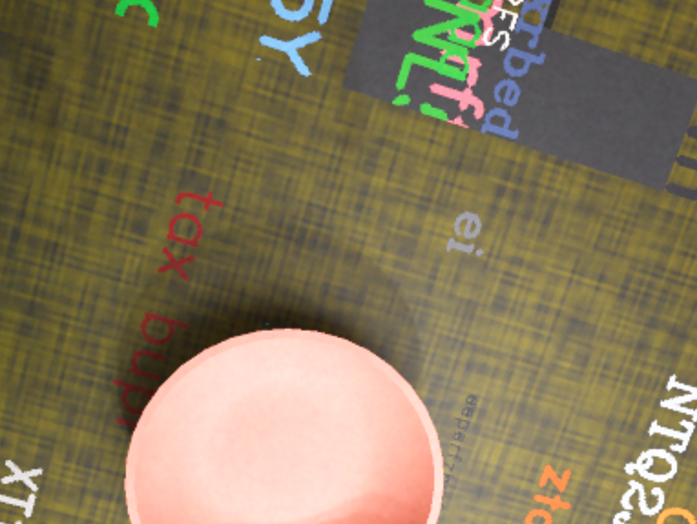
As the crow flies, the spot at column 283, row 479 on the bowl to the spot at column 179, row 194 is 10.7 centimeters.
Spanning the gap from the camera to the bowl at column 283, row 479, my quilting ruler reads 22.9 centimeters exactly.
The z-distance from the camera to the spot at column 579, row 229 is 23.9 centimeters.
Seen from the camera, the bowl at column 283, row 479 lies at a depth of 22.9 centimeters.
